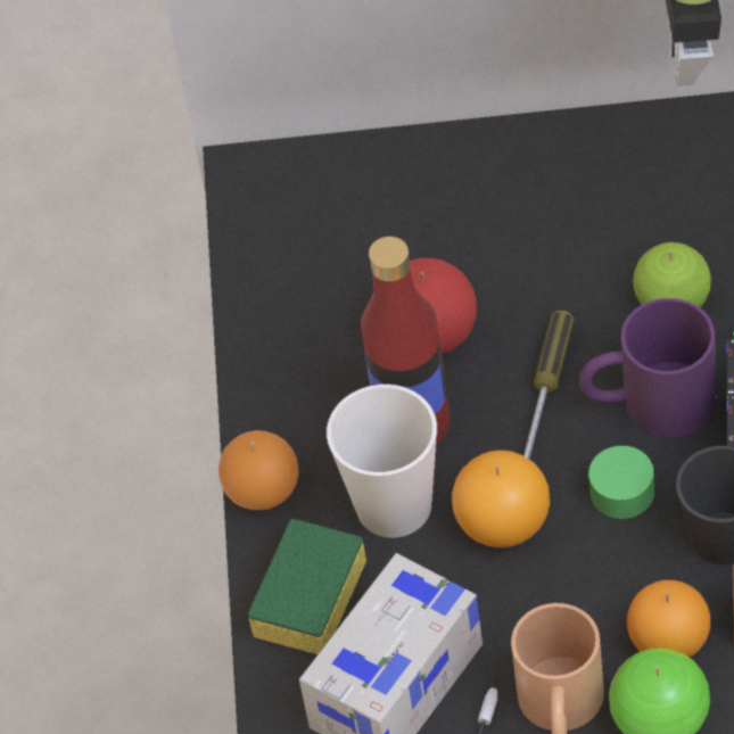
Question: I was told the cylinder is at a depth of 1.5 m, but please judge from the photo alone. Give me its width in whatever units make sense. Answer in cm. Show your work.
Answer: Distance from the camera: about 310.6 cm
Edge pixels: (590, 482), (653, 482)
Size in pixels = 653 - 590 = 63 px
Focal length: about 3880 px
Real size = distance from the camera * size in pixels / focal length = 310.6 * 63 / 3880 = 5.0 cm
